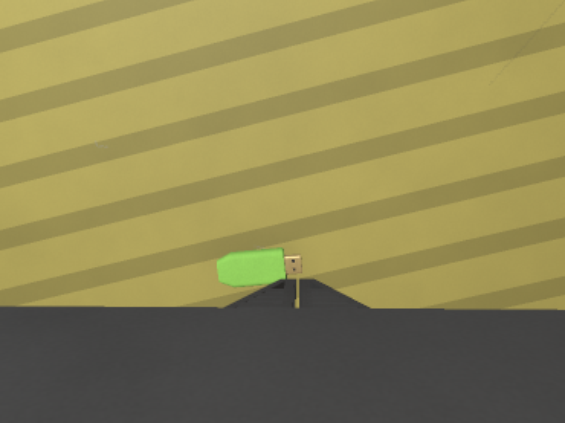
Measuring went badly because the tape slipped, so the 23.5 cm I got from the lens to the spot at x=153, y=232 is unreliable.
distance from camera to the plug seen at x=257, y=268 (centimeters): 18.4
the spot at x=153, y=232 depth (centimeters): 19
